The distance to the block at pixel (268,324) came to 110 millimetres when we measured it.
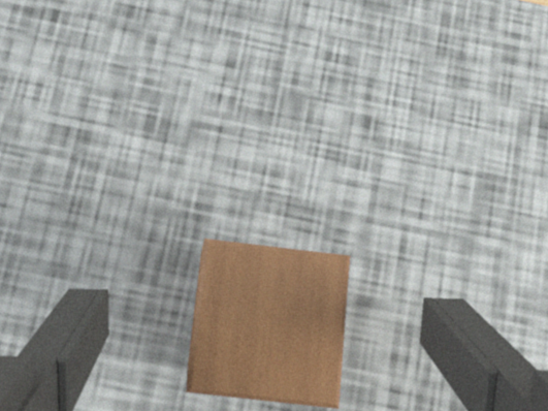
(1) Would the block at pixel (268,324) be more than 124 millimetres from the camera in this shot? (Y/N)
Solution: N.
